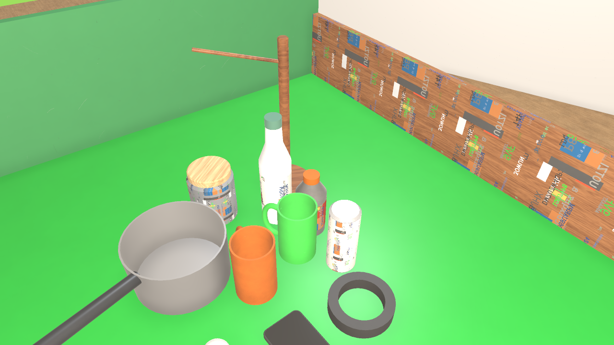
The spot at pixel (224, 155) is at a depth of 102 centimetres.
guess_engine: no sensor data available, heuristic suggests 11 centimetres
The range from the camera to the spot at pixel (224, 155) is 102 centimetres.
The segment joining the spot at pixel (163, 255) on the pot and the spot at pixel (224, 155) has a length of 31 centimetres.
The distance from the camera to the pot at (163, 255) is 79 centimetres.
